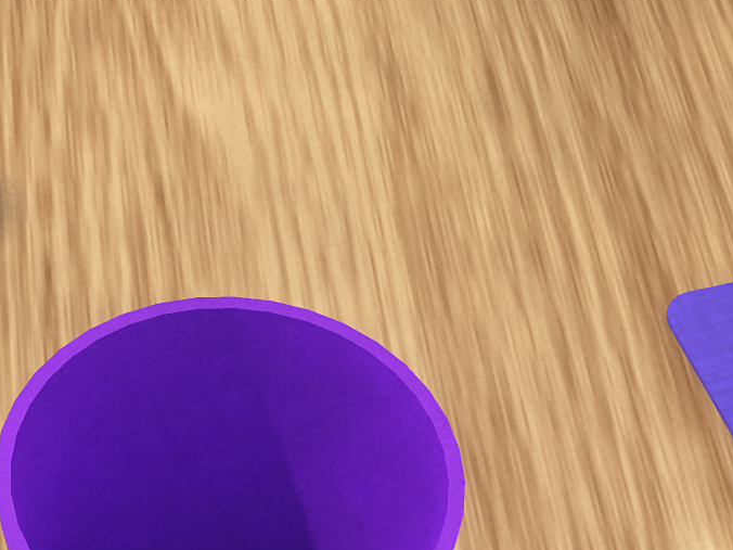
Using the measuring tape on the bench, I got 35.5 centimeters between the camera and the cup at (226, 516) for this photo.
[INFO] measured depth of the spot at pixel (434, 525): 31.5 centimeters
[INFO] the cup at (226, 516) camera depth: 35.5 centimeters
